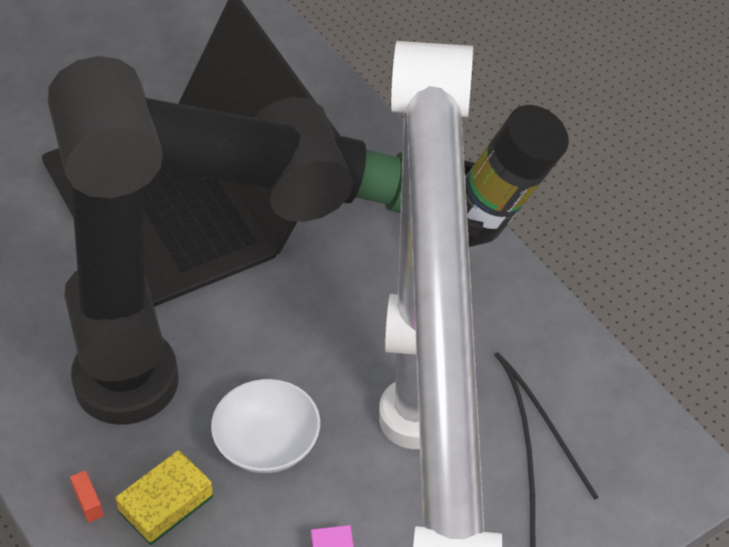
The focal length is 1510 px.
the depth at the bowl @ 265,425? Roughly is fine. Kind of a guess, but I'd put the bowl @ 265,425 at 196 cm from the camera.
185 cm.
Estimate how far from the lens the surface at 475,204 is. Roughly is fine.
179 cm.
